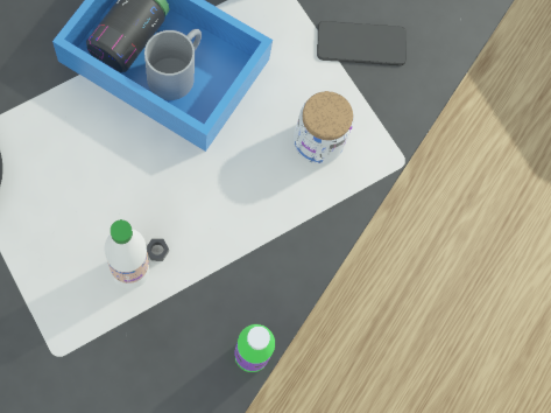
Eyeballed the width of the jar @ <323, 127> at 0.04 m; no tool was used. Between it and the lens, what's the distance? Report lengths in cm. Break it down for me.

Real size ~ 8.3 cm
Endpoints: (298, 117), (348, 138)
Size in the image = sqrt((348 - 298)**2 + (138 - 117)**2) = 54 px
Focal length ~ 960 px
Depth = focal length * real size / size in the image = 960 * 8.3 / 54 = 147.6 cm
